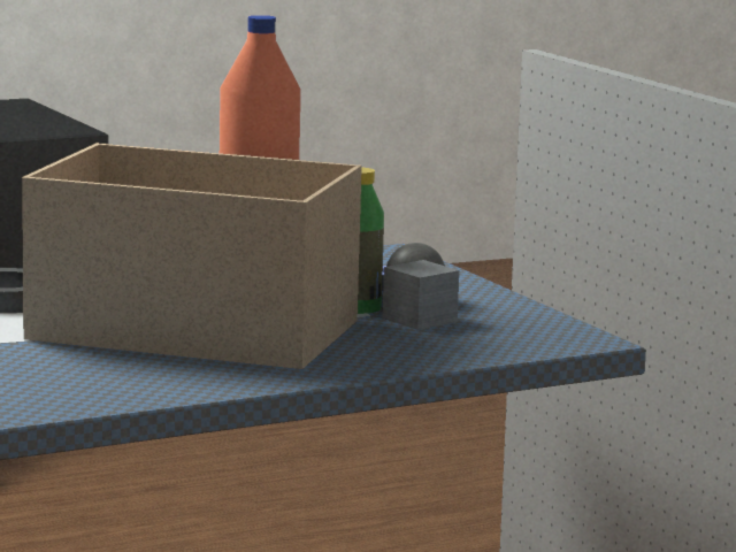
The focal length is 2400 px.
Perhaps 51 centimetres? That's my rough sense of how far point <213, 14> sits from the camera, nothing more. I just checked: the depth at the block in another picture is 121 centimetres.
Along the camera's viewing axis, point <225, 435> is 511 centimetres out.
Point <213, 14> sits 621 centimetres from the camera.
